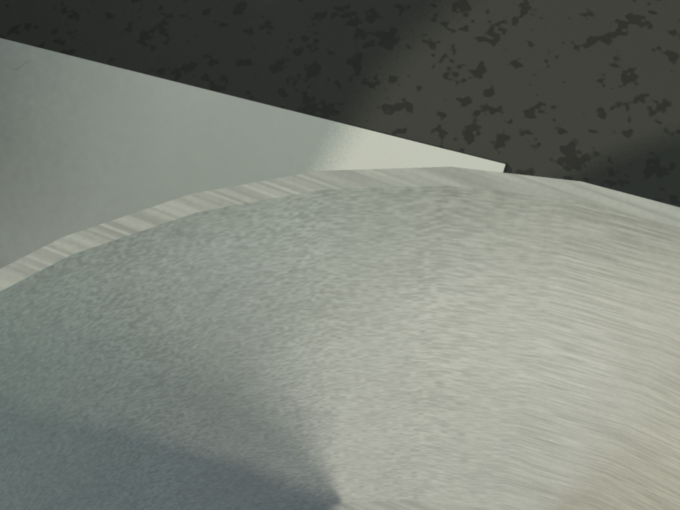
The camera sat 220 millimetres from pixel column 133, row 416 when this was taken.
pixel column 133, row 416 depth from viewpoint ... 220 millimetres
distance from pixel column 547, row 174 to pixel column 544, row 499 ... 85 millimetres
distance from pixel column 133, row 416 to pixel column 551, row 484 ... 81 millimetres
